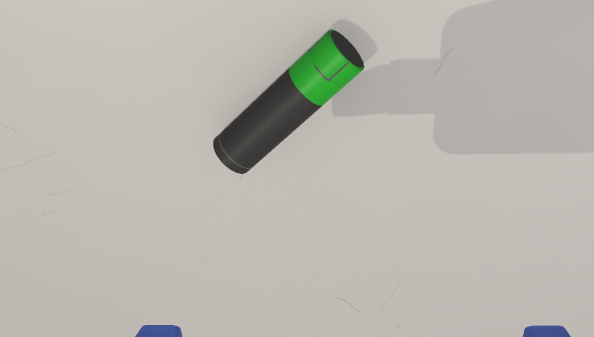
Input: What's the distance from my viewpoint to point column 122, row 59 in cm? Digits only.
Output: 19
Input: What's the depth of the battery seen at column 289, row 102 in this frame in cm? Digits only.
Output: 18
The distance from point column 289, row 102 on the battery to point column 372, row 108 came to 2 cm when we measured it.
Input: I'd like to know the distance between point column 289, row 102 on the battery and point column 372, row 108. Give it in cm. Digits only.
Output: 2
